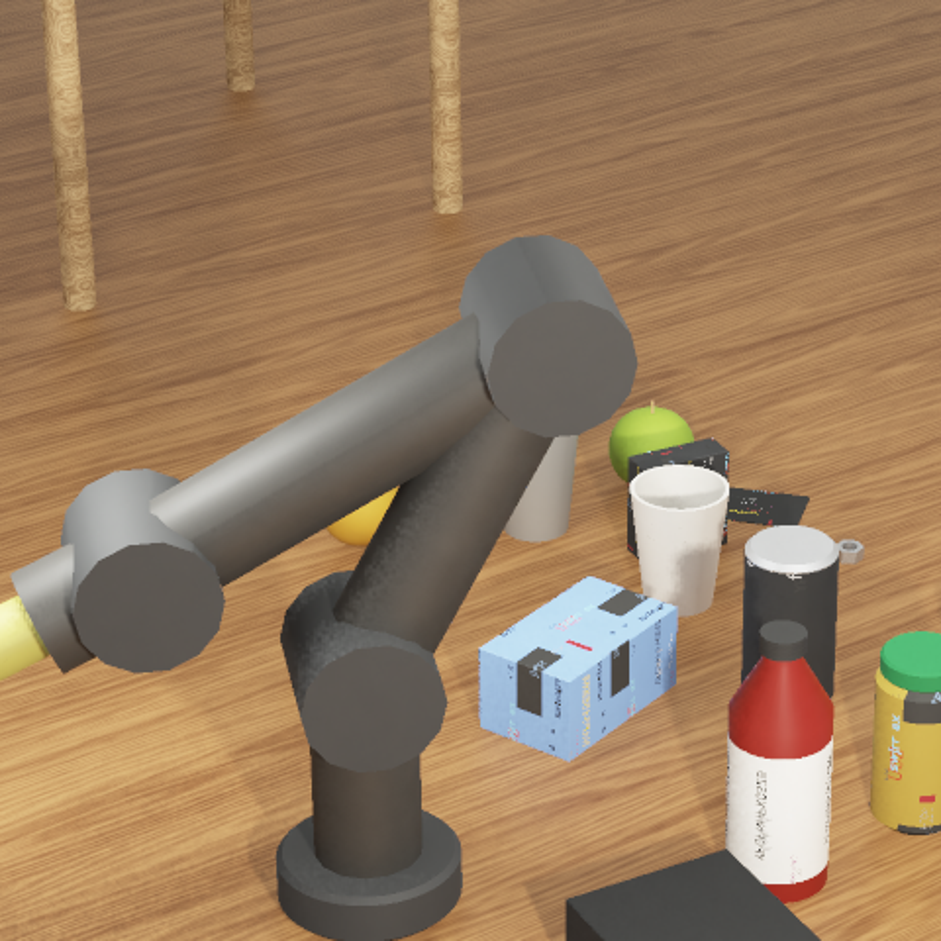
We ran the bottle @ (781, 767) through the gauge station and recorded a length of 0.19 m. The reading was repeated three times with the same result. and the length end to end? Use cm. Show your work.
Real span ≈ 19.0 cm (as stated)
No estimate is needed, so the answer is 19.0 cm.
